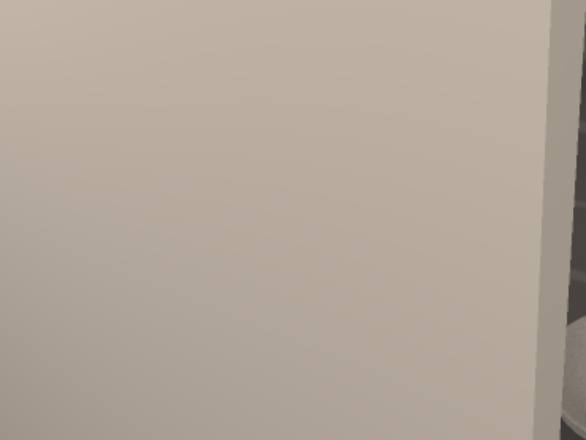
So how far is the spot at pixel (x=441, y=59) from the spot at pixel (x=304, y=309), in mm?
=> 266
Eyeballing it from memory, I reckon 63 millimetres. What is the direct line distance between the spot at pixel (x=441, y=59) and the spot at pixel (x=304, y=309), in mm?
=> 266
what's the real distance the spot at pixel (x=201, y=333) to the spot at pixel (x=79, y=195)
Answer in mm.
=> 151
